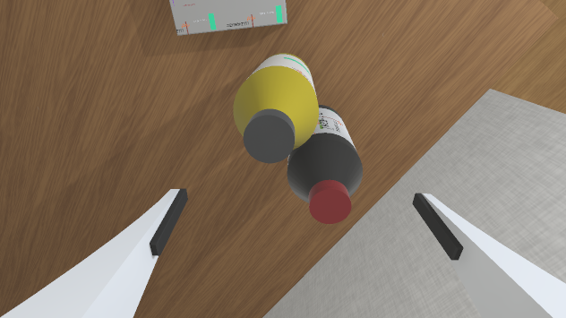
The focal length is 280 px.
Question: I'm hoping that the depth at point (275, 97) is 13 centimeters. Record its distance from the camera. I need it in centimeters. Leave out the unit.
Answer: 18.2

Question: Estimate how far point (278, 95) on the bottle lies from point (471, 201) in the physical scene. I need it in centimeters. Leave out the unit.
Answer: 64

